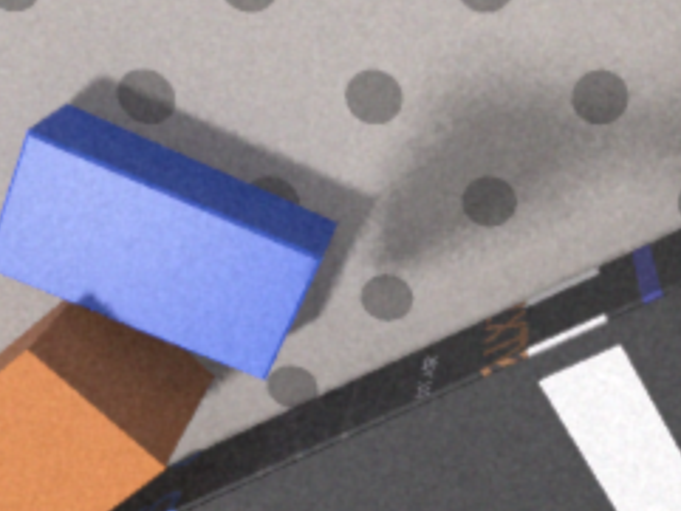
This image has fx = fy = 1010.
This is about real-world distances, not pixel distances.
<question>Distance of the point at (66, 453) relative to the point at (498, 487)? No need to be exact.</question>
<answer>0.08 meters.</answer>
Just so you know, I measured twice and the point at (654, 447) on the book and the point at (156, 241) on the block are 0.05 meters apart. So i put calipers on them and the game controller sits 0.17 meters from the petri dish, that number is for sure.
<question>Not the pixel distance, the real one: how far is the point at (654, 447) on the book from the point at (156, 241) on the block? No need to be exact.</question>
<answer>0.05 meters.</answer>
